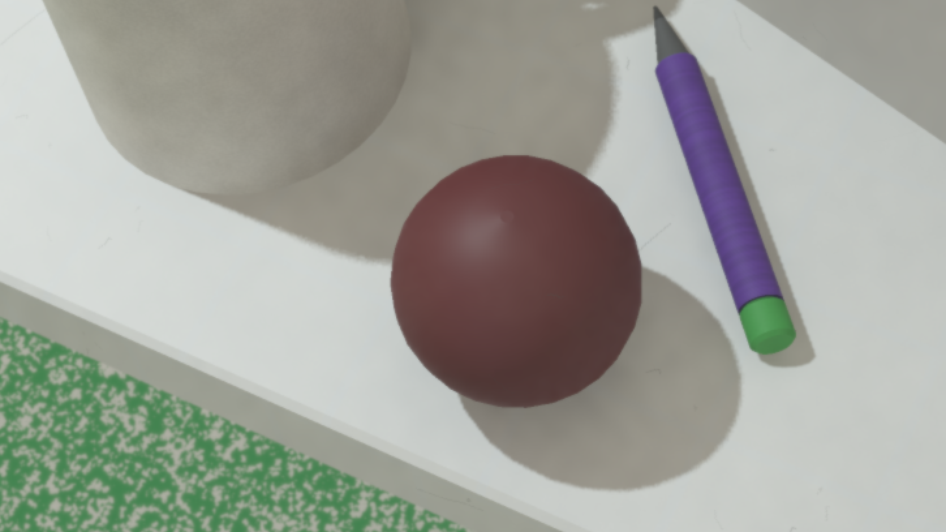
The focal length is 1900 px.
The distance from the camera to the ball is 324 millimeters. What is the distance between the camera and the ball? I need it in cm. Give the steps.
Distance from the camera = 32.4 cm (your figure)
No estimate is needed, so the answer is 32.4 cm.
